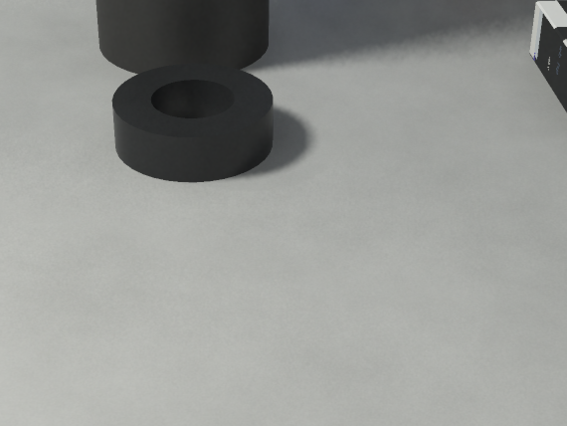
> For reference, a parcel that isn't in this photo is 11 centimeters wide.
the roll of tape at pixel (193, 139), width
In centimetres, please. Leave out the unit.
6
